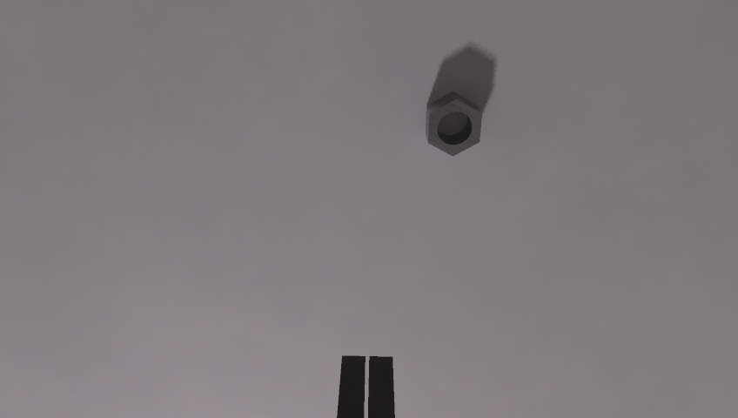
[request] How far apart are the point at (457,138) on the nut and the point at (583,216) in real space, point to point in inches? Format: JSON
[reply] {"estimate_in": 2.3}
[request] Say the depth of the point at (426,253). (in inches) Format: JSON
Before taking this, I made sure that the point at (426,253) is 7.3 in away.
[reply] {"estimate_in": 7.3}
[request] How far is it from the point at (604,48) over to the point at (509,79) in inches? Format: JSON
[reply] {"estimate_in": 1.1}
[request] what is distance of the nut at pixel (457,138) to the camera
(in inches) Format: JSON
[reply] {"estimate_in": 6.3}
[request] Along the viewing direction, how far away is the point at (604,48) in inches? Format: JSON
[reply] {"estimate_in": 5.9}
